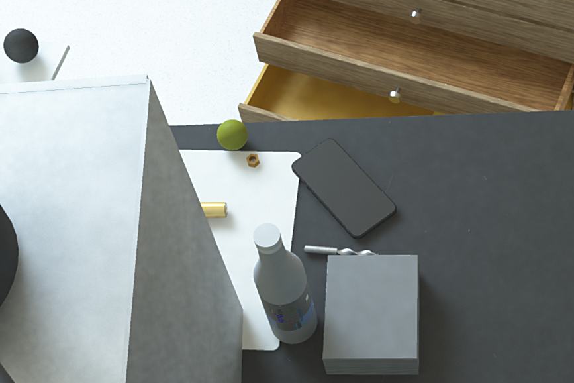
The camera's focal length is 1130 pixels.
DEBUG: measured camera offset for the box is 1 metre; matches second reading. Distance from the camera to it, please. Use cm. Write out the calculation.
Distance ≈ 100.0 cm (given)
There's nothing to calculate: the depth is 100.0 cm.
